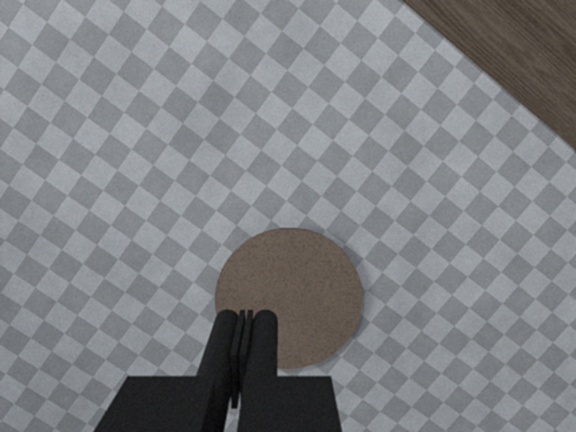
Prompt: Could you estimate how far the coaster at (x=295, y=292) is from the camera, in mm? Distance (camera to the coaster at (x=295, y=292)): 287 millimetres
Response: The depth is 287 millimetres.

